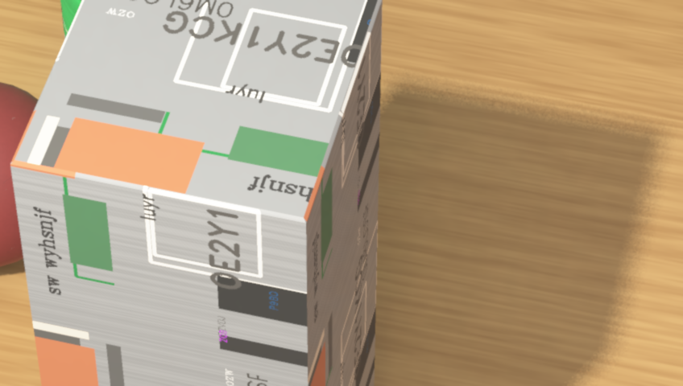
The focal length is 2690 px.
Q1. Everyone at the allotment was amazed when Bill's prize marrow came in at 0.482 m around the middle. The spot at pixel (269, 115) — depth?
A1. Looks like 0.611 m.

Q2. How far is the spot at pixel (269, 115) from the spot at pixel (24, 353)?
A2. I get 0.211 m.

